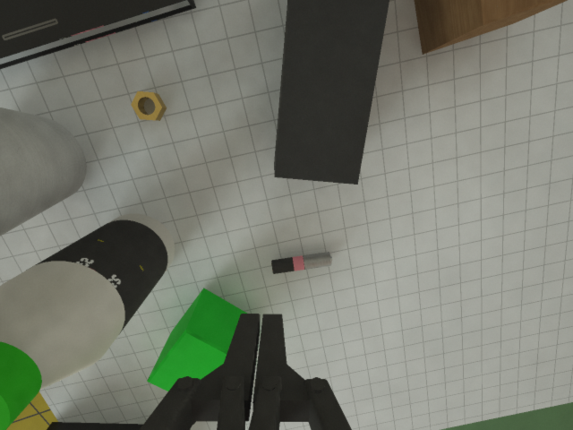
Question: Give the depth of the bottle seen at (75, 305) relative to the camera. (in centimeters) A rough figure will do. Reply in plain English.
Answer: 12 centimeters or so.

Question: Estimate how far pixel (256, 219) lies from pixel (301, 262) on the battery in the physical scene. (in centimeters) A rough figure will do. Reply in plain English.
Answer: 5 centimeters or so.

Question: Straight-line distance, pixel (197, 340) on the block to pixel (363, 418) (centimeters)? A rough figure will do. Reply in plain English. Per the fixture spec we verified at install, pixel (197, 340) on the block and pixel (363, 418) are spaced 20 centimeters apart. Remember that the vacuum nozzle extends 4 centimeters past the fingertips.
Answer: I'll go with the given 20 centimeters.

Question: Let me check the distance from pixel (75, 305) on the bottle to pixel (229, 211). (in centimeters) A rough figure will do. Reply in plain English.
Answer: 11 centimeters

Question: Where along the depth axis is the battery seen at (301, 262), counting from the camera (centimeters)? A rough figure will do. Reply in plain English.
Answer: It's 21 centimeters away.

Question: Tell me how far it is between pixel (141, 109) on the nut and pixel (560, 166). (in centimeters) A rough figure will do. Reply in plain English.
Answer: Straight line: 30 centimeters.

